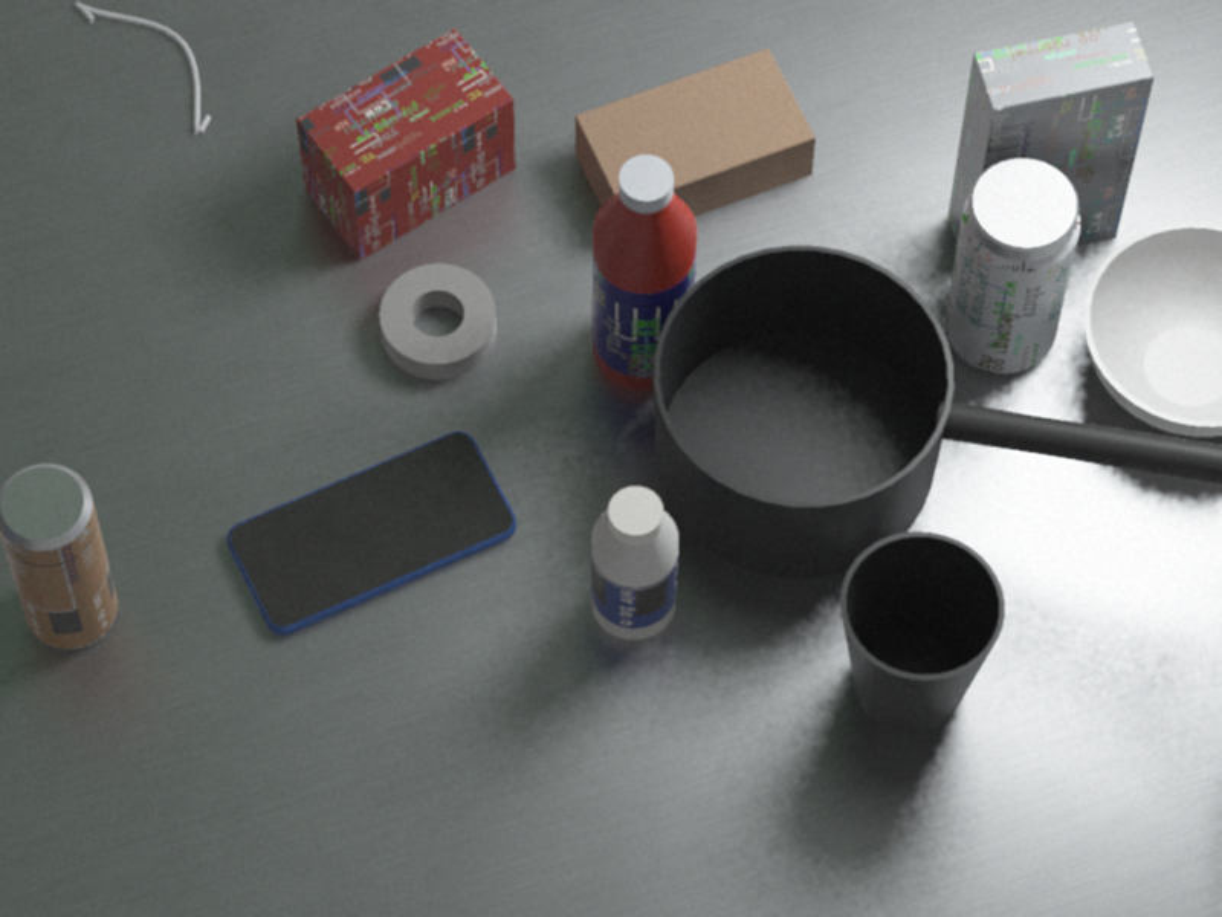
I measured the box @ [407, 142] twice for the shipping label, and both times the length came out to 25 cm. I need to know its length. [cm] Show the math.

Real size = 25.0 cm (given)
So the length is 25.0 cm.
